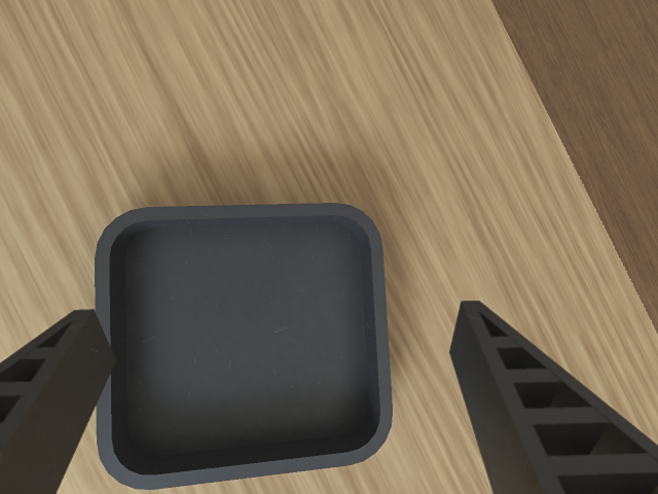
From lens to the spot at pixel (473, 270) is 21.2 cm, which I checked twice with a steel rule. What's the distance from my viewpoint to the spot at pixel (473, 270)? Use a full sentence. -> The distance from the camera to the spot at pixel (473, 270) is 21.2 cm.
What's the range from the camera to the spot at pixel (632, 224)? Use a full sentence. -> The depth of the spot at pixel (632, 224) is 86.4 cm.
